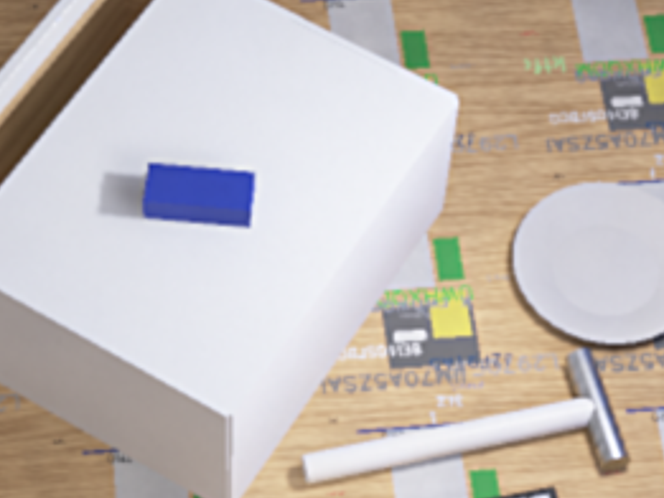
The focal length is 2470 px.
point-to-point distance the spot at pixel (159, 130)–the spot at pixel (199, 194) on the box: 0.3 feet
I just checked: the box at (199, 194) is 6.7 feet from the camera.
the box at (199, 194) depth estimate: 6.7 feet
